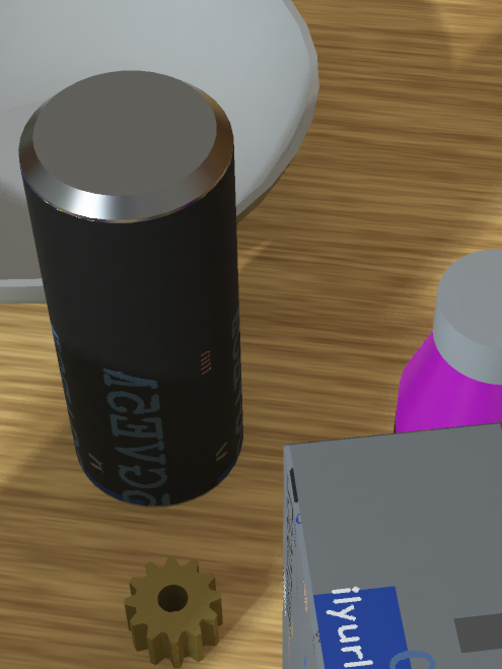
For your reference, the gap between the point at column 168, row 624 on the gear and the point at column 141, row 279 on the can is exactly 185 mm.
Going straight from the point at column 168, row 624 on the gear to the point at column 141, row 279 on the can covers 185 mm.
